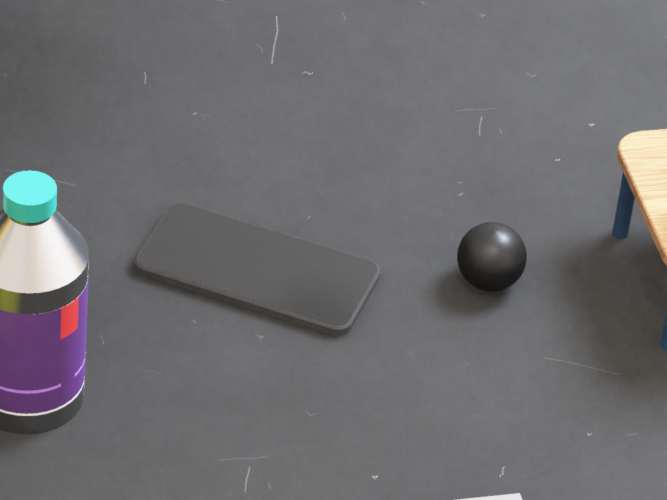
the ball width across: 0.04 meters
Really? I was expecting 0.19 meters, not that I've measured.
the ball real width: 0.04 meters
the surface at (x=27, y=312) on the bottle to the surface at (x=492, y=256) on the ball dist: 0.31 meters
